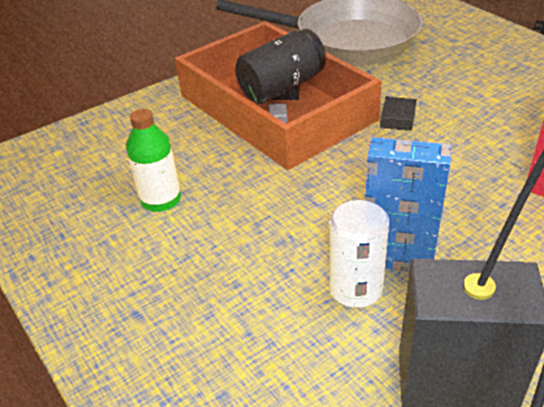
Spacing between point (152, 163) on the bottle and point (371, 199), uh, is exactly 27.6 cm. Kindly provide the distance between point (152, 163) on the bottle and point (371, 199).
27.6 cm
